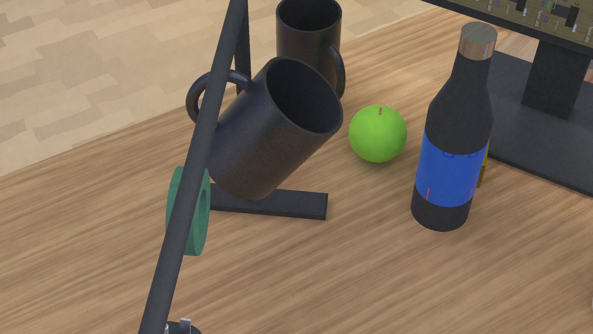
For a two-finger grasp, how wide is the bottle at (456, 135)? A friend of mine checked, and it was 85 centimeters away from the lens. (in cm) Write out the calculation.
Distance from the camera = 85.0 cm, as given
Edge pixels: (426, 118), (490, 134)
Size in the image = sqrt((490 - 426)^2 + (134 - 118)^2) = 66 px
Focal length: about 790 px
Physical size = distance from the camera * size in the image / focal length = 85.0 * 66 / 790 = 7.1 cm
